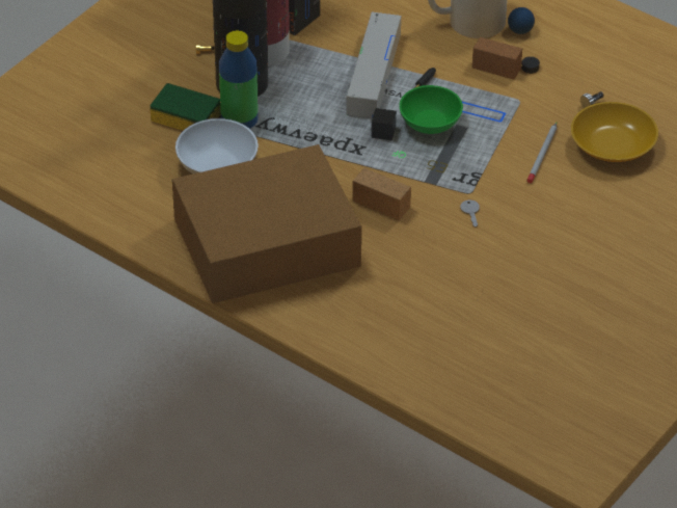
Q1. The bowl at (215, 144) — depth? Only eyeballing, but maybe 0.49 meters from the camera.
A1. About 3.62 meters

